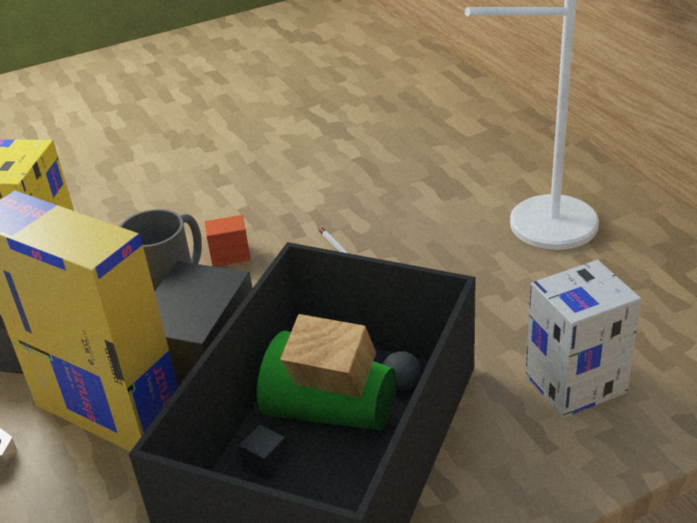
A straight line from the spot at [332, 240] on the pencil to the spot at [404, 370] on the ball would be 11.1 inches long.
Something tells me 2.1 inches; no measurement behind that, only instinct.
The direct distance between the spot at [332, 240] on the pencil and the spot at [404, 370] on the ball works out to 11.1 inches.
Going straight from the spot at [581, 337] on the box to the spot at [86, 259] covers 17.3 inches.
